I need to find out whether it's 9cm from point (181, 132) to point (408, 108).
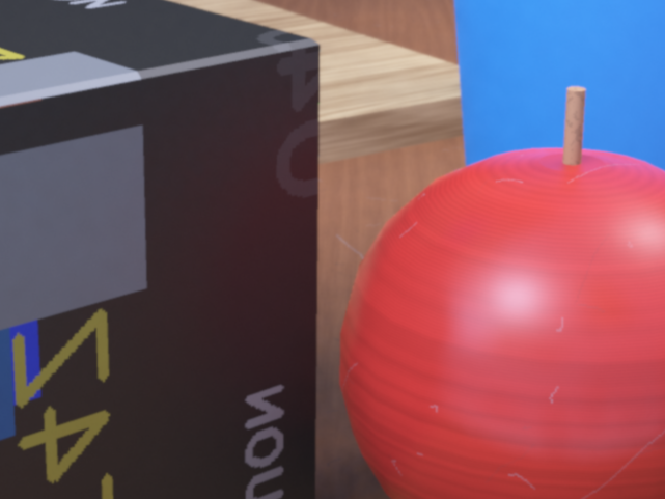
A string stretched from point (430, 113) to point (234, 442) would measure 22cm.
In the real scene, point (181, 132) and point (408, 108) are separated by 23cm, point to point.
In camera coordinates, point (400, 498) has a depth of 25cm.
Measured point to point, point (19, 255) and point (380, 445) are 6cm apart.
